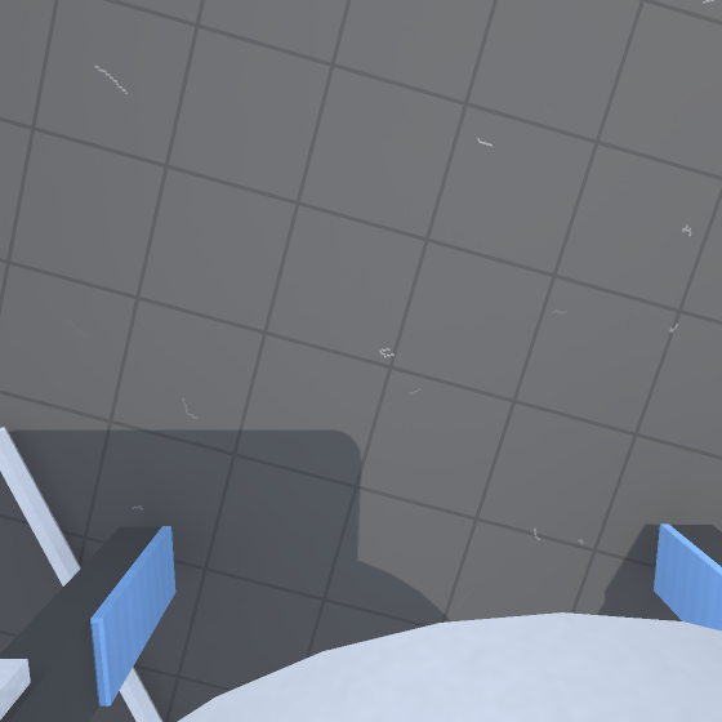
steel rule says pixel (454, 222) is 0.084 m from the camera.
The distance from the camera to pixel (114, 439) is 0.089 m.
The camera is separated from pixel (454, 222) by 0.084 m.
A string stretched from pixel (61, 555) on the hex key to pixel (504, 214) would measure 0.092 m.
